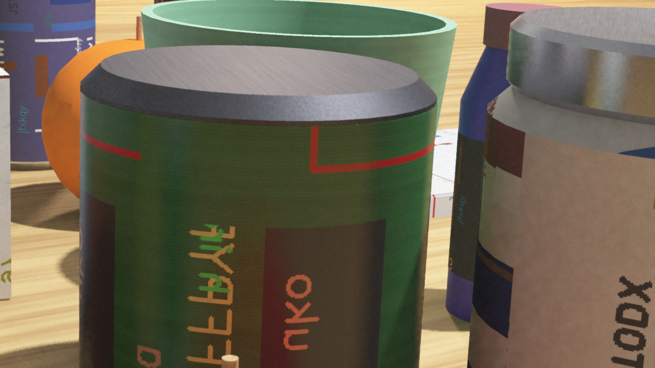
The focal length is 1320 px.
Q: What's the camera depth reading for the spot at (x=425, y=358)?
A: 42.2 cm
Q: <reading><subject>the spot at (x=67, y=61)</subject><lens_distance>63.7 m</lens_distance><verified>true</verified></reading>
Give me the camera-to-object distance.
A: 63.7 m can't be right. It looks like about 63.7 cm.
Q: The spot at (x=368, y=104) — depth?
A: 25 cm
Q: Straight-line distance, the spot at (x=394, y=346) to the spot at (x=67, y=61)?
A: 40.6 cm
